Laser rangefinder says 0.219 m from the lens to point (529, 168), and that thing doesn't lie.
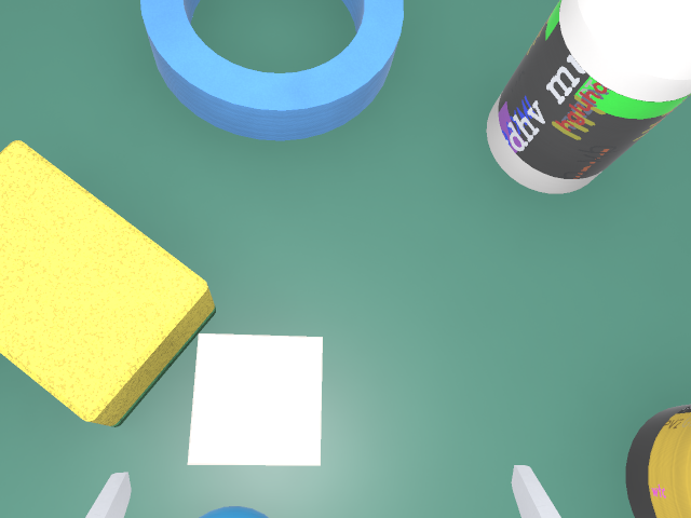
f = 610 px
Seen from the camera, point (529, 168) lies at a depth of 0.219 m.
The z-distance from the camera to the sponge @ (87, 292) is 0.166 m.
